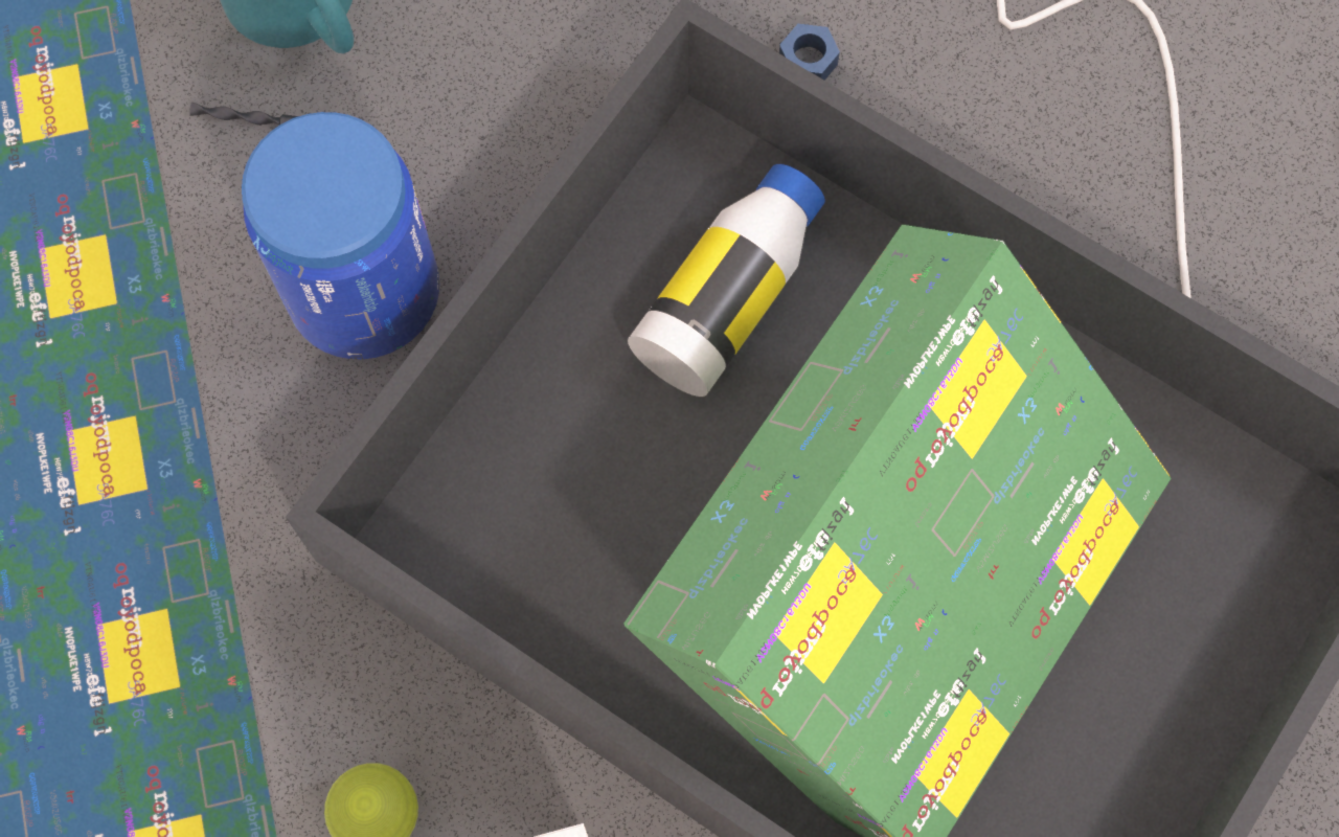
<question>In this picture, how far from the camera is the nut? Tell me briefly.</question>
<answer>Maybe 0.994 m.</answer>
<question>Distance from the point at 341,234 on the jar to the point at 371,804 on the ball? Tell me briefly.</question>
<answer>~0.239 m</answer>
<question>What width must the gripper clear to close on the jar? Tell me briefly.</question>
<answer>roughly 0.071 m</answer>
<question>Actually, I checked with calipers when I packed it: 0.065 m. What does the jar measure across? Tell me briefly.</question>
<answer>0.065 m wide.</answer>
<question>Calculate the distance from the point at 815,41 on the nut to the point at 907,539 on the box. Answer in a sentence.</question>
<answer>It comes to 0.286 m.</answer>
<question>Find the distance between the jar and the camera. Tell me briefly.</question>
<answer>0.769 m.</answer>
